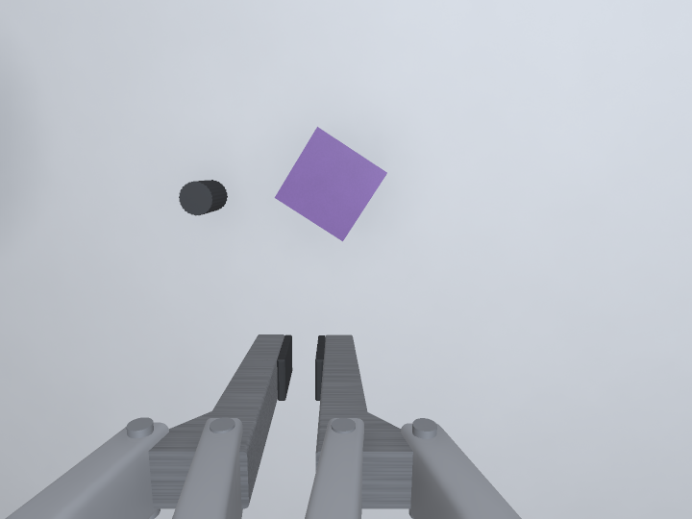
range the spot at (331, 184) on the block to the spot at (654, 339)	0.225 m
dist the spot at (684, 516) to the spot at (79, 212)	0.444 m
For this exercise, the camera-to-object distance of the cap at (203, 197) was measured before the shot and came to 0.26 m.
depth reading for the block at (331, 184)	0.241 m
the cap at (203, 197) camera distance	0.26 m
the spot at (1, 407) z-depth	0.325 m
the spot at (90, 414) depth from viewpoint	0.323 m
